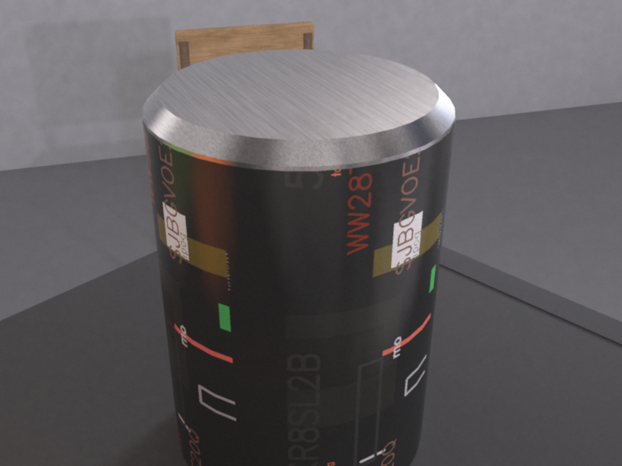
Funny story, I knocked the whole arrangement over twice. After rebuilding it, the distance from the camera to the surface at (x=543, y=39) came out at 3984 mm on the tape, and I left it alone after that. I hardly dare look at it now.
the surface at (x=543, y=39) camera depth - 3984 mm
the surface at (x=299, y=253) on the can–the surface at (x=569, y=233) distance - 2977 mm
